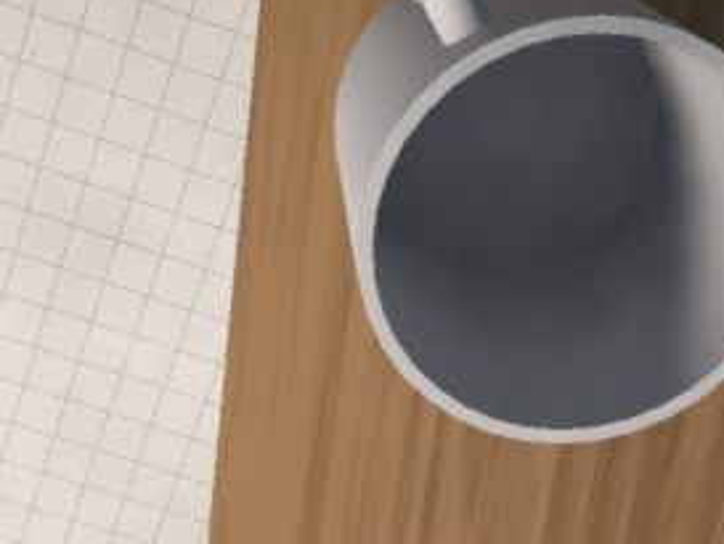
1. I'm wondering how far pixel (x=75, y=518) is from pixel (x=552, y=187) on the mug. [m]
0.163 meters
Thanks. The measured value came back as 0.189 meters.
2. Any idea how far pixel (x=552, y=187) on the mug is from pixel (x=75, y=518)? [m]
0.189 meters
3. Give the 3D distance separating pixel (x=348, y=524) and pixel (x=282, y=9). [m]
0.169 meters
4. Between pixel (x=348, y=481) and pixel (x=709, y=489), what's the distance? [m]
0.119 meters
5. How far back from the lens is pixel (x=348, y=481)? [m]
0.439 meters
